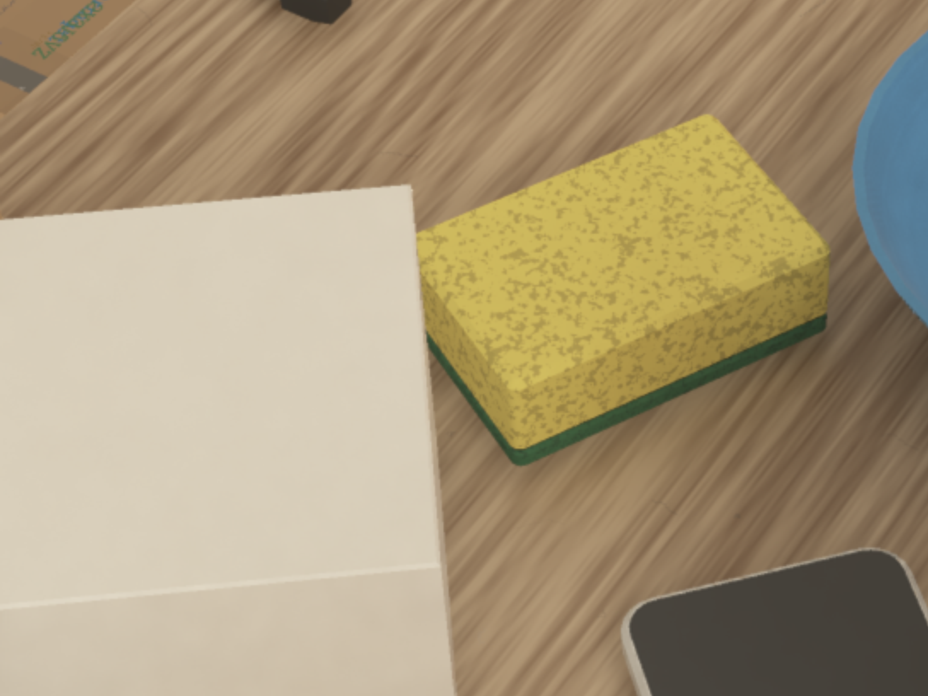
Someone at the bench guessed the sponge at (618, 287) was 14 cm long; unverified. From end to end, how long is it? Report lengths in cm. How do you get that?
Distance from the camera ~ 76.6 cm
Edges: (440, 363), (792, 204)
Size in the image = sqrt((792 - 440)**2 + (363 - 204)**2) = 386 px
Focal length ~ 2860 px
Real size = distance from the camera * size in the image / focal length = 76.6 * 386 / 2860 = 10.3 cm
